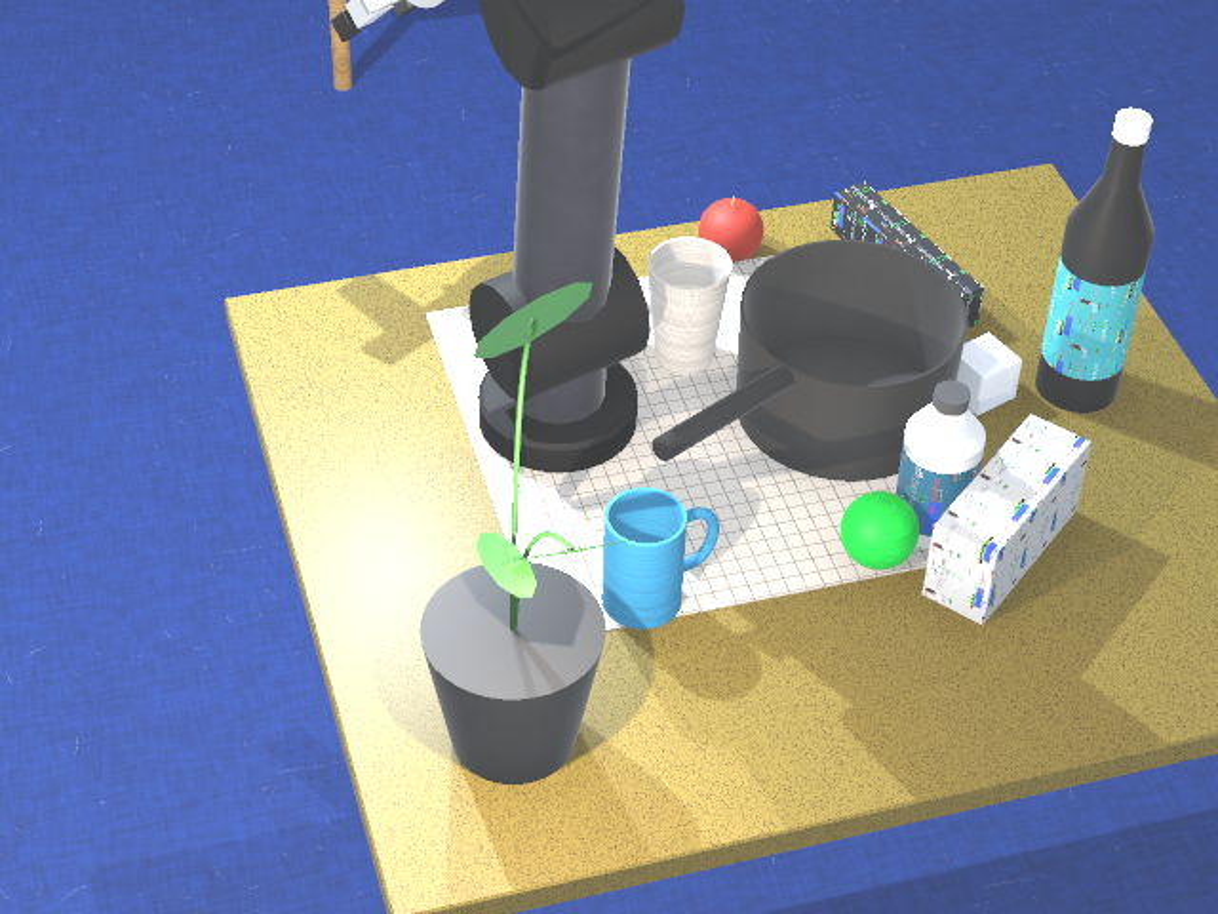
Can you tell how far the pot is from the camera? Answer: ~7.3 feet
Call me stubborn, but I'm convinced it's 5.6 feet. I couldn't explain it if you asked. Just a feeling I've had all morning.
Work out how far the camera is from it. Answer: ~7.3 feet
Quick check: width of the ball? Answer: ~0.2 feet
